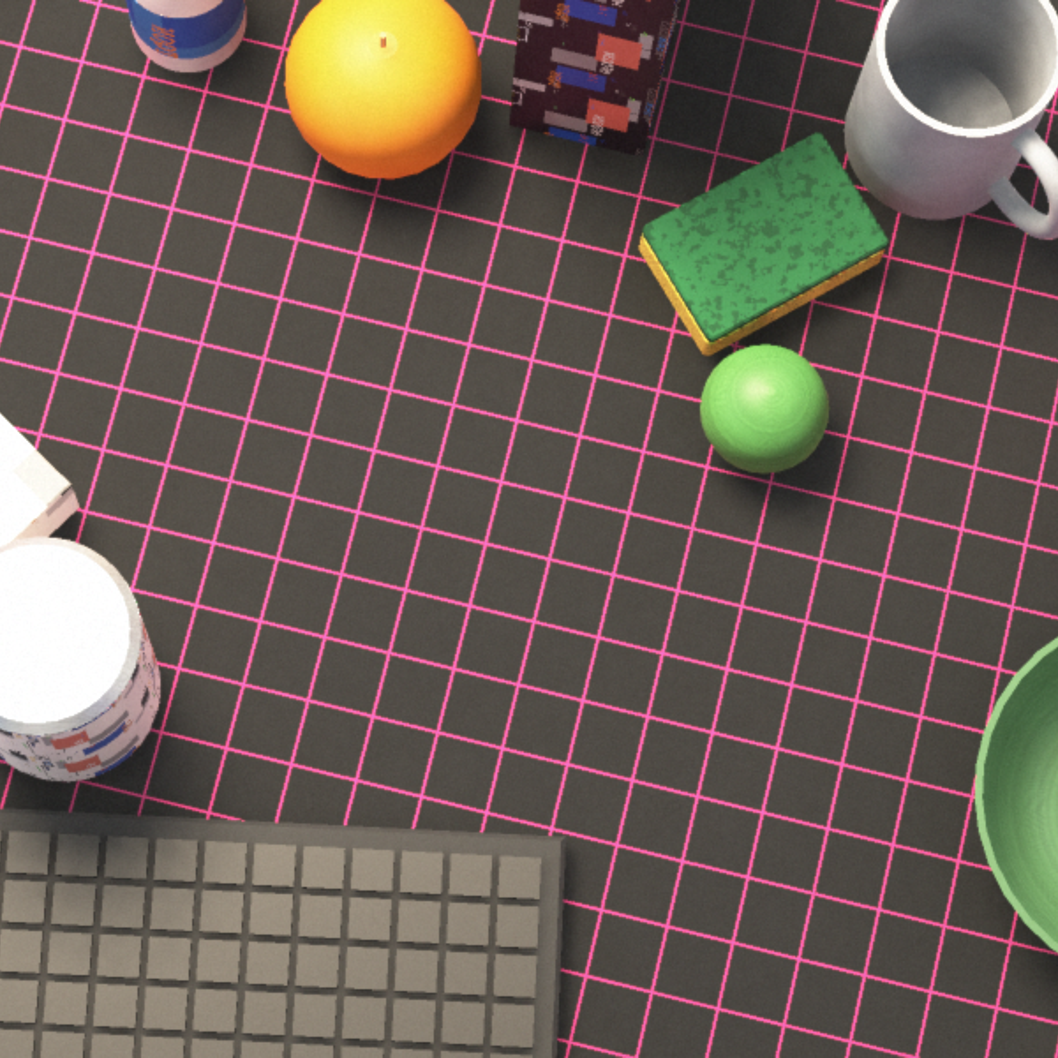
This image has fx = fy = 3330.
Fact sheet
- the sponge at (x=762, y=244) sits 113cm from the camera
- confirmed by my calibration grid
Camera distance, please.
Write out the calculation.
Distance = 113.0 cm, as given
So the depth is 113.0 cm.
